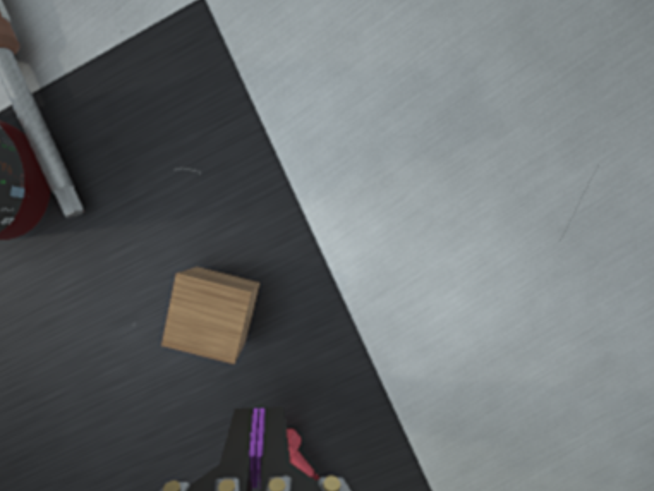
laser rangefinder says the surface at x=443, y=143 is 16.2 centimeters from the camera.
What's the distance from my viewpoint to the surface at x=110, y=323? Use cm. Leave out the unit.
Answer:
15
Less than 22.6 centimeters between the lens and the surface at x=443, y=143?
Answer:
Yes
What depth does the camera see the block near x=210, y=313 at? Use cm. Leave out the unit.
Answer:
12.7
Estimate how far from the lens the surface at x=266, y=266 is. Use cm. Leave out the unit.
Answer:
15.6
